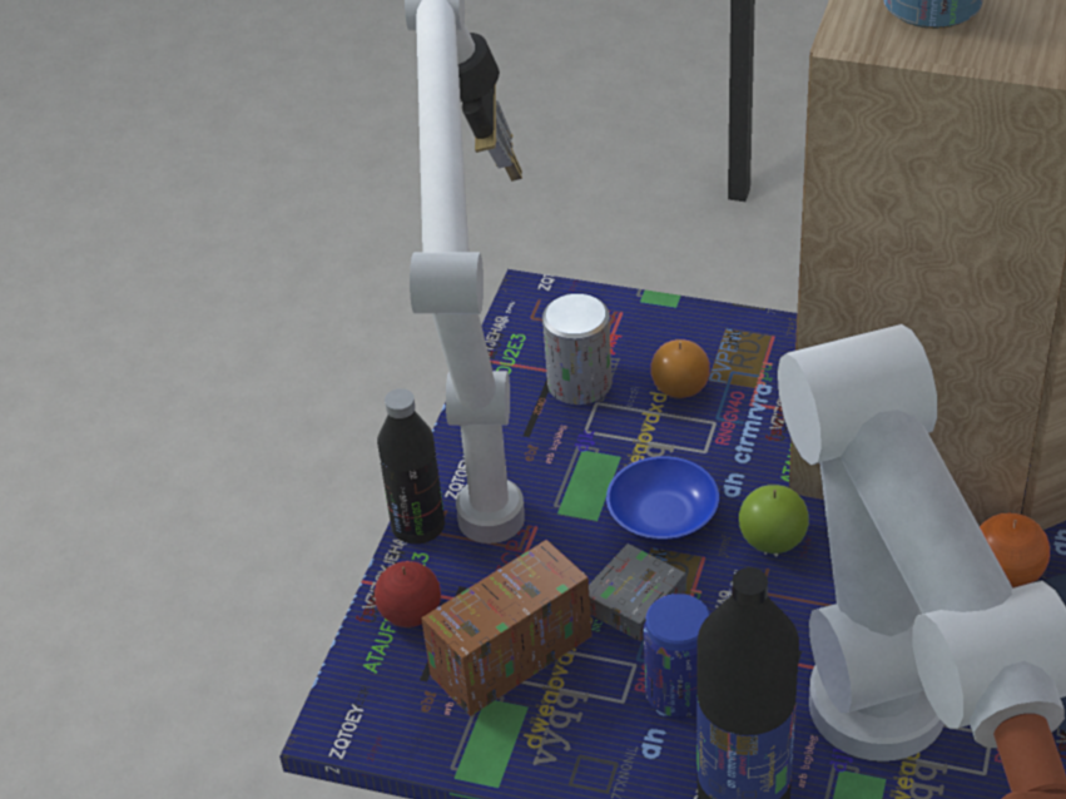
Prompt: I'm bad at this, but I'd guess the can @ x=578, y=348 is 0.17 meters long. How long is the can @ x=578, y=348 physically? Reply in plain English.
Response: My estimate is 0.12 meters.

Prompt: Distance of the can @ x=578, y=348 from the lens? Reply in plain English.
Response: 2.19 meters, roughly.

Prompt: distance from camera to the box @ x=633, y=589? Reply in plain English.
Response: I'd estimate 2.02 meters.

